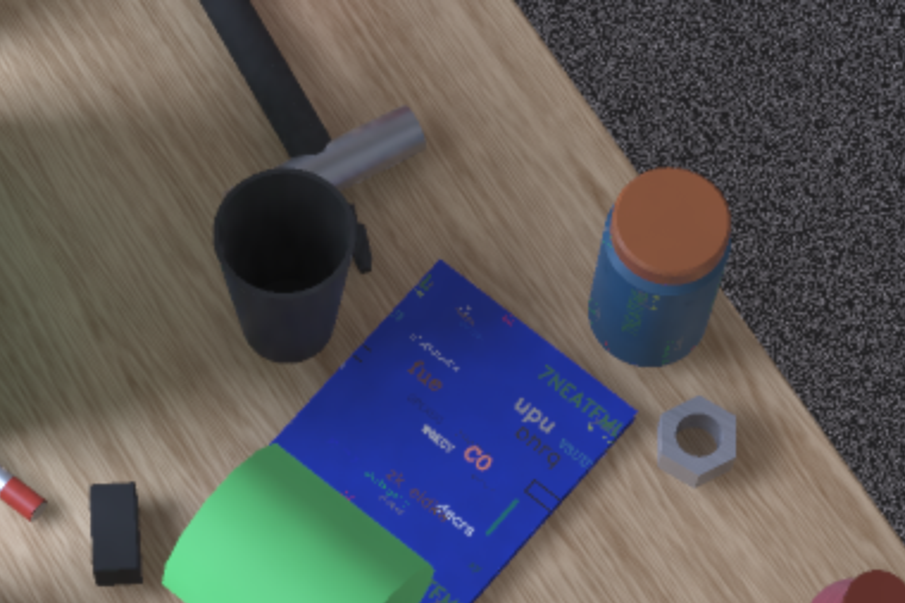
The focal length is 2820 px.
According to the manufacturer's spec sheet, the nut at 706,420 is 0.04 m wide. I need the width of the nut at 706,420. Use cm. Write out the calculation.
Physical size = 4.0 cm, as given
There's nothing to calculate: the width is 4.0 cm.
